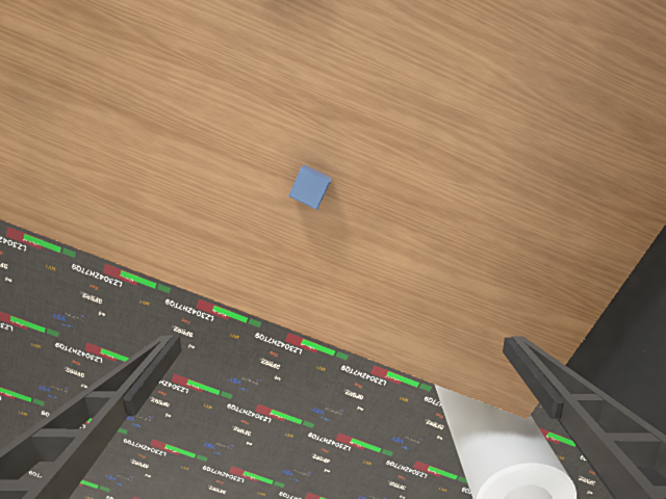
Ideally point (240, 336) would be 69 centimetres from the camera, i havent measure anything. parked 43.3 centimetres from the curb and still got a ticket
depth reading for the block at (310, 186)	26.8 centimetres
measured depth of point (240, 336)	126.4 centimetres
